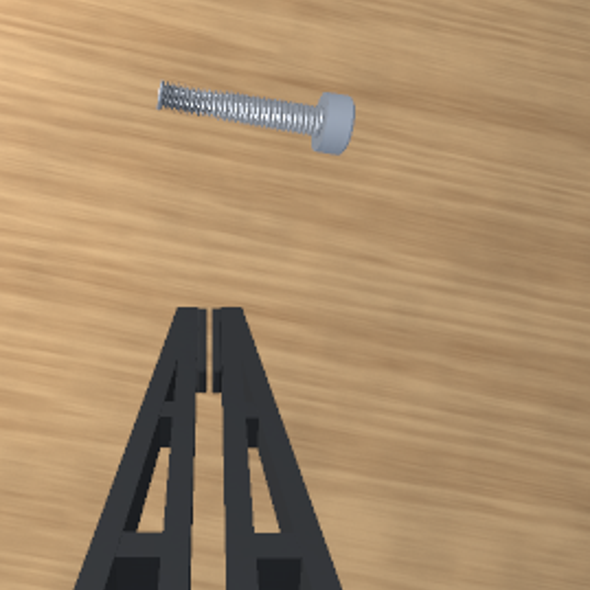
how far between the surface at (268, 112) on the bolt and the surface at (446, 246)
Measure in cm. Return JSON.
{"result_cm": 14.8}
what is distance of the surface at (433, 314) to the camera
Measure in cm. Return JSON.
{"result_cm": 41.8}
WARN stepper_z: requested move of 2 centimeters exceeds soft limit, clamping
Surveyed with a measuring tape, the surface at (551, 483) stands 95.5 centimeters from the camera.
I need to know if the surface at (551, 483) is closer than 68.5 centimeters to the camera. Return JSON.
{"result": false}
